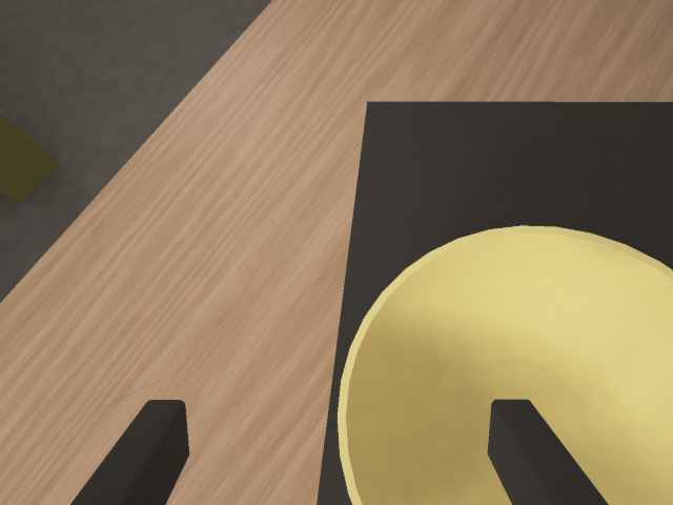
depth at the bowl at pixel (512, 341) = 0.207 m.
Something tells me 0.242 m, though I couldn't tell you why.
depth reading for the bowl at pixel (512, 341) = 0.207 m.
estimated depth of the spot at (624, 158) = 0.236 m.
